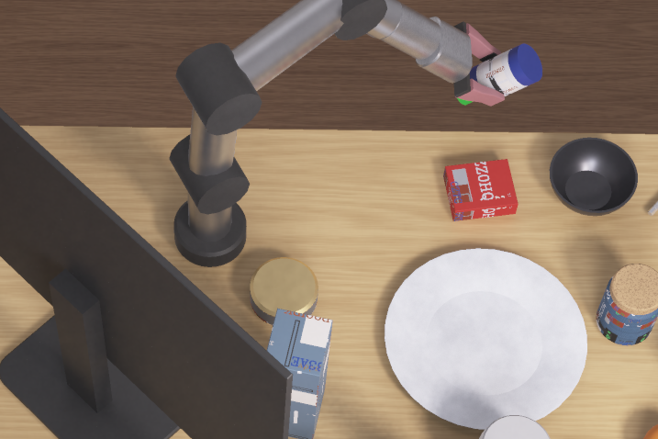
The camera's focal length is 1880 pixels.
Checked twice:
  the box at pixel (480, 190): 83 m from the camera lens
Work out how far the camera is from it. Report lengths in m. 83 m can't be right. It looks like about 2.4 m.
